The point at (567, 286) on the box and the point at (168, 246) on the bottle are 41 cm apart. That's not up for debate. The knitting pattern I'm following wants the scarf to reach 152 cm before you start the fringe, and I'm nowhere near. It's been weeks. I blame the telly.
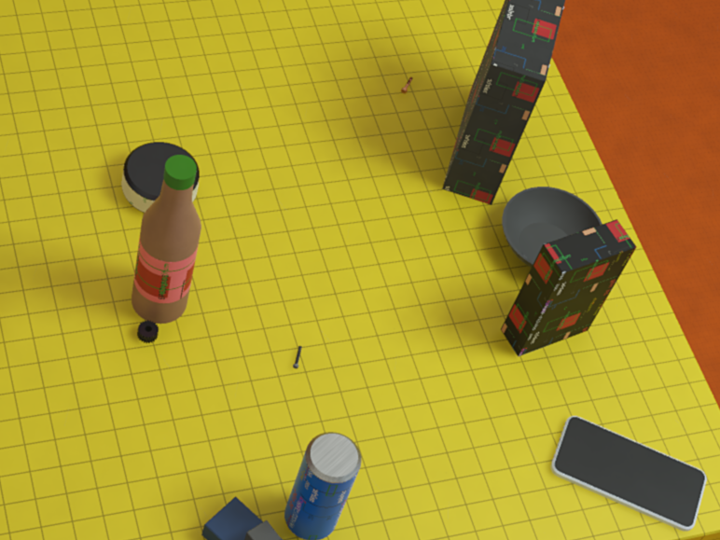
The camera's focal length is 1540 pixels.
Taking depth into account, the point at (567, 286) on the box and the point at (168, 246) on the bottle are 41 cm apart.
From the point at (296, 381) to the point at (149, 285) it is 18 cm.
